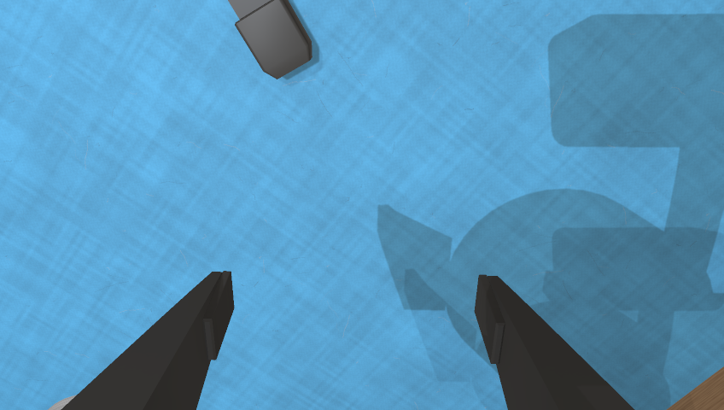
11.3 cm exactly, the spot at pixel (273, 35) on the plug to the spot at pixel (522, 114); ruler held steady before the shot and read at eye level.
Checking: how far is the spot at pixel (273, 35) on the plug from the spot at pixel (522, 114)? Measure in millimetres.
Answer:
113 millimeters
